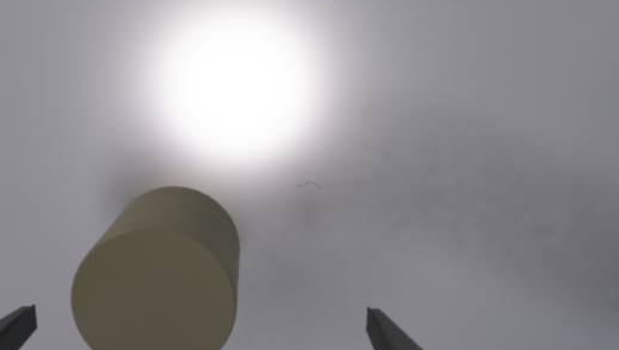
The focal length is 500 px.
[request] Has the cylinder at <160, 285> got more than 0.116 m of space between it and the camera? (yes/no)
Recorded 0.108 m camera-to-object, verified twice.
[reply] No
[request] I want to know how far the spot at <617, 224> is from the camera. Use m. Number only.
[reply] 0.158
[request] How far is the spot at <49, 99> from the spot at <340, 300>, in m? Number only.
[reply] 0.103
